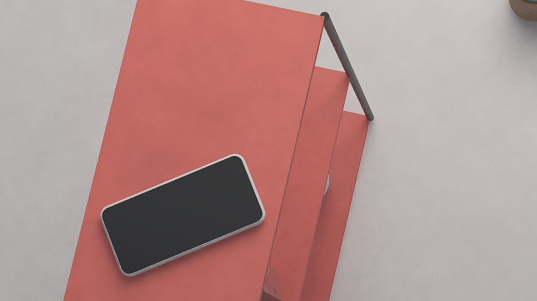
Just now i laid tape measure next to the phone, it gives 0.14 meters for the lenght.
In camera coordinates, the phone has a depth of 1.77 meters.
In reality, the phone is 0.07 meters wide.
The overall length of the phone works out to 0.14 meters.
